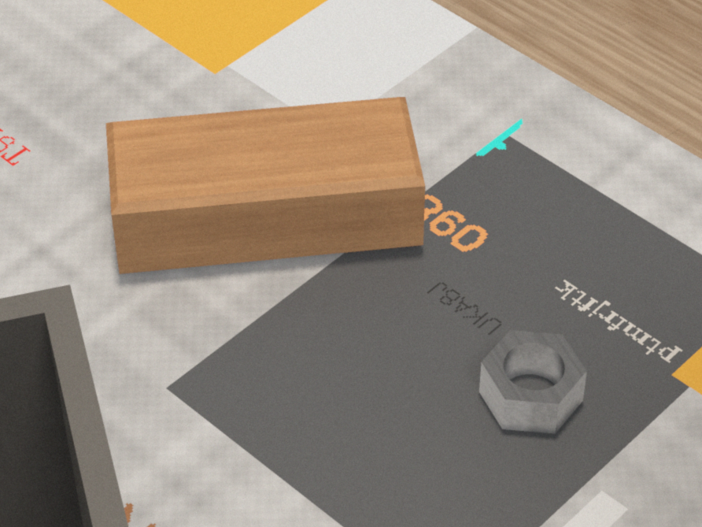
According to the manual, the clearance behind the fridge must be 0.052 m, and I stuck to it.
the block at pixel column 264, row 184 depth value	0.349 m.
